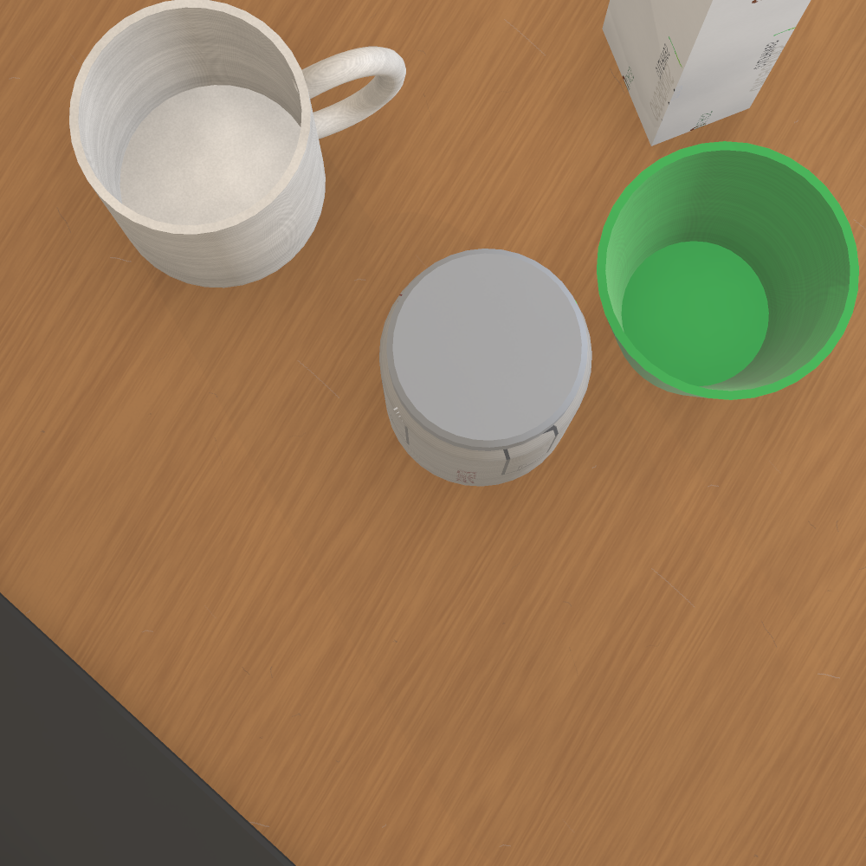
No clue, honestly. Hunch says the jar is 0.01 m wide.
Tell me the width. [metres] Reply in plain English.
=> 0.069 m, roughly.
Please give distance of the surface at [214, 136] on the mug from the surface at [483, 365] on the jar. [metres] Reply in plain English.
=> Just about 0.182 m.
